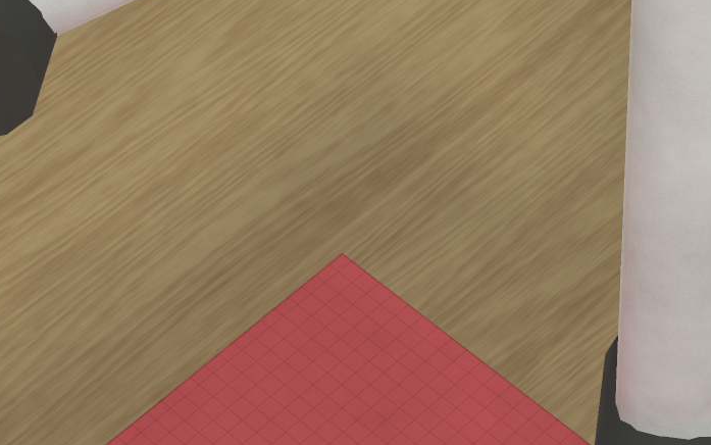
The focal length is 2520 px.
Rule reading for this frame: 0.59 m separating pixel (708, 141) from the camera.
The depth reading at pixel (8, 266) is 1.563 m.
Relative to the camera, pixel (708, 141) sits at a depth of 0.59 m.
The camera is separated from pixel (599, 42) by 1.701 m.
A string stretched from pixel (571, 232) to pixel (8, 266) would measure 0.355 m.
